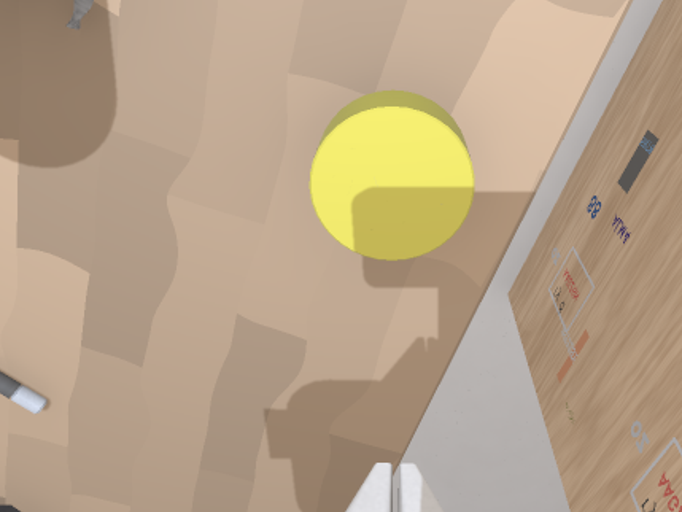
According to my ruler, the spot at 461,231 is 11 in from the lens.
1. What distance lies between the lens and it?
11 in.
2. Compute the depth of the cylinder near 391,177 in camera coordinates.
9.5 in.
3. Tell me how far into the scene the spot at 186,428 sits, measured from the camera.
14 in.
